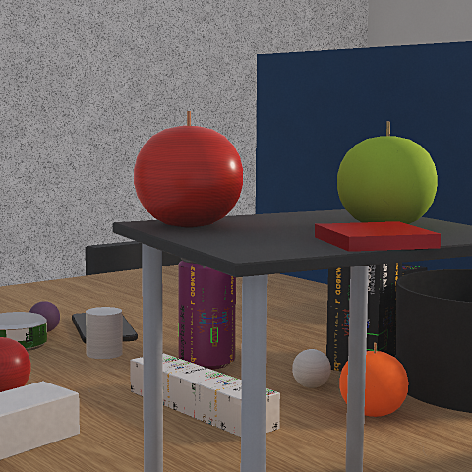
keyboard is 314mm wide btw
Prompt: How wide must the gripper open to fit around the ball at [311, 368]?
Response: 41mm.

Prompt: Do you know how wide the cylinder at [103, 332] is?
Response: 43mm.

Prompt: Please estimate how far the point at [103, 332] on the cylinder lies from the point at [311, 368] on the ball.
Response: 275mm.

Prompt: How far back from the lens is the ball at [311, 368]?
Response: 974mm.

